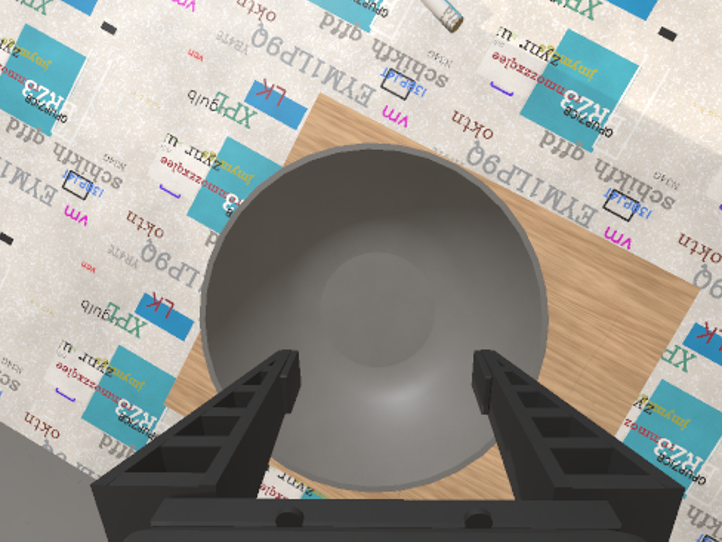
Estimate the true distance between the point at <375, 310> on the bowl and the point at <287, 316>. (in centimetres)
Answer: 5
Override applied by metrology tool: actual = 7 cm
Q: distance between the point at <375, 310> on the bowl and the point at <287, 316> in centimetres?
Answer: 7
